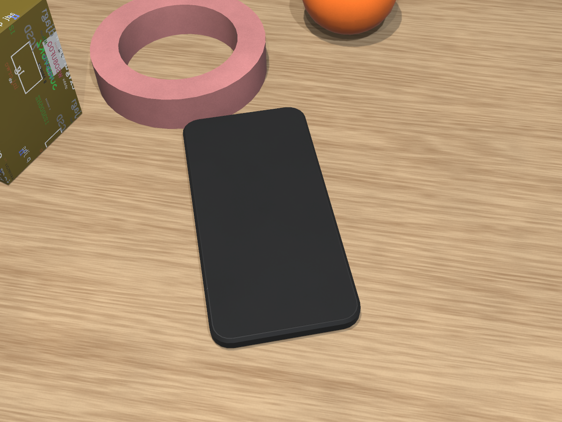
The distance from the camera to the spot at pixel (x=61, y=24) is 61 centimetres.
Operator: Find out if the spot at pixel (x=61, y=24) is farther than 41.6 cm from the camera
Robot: yes
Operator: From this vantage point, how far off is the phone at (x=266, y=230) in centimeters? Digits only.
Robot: 45.4
